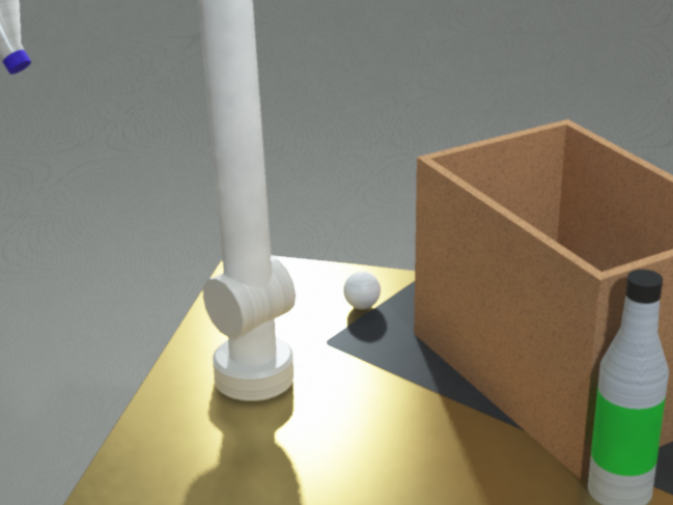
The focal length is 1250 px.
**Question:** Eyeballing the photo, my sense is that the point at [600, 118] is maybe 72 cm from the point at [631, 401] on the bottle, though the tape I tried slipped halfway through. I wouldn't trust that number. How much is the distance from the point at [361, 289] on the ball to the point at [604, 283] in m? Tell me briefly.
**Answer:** They're about 0.408 metres apart.

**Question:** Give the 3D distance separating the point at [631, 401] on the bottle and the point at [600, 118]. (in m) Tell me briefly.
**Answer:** Around 3.197 metres.

